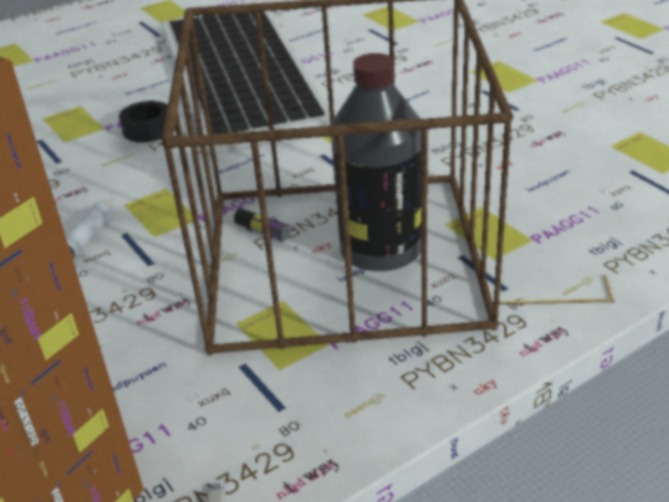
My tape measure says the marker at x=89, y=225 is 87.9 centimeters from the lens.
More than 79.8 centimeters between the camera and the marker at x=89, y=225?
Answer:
yes
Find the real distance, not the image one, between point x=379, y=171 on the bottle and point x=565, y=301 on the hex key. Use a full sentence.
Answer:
Measured in 3D, the distance from point x=379, y=171 on the bottle to point x=565, y=301 on the hex key is 19.3 centimeters.
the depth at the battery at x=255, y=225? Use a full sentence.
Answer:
The distance from the camera to the battery at x=255, y=225 is 87.2 centimeters.
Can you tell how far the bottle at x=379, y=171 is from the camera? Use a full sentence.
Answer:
Seen from the camera, the bottle at x=379, y=171 lies at a depth of 75.8 centimeters.
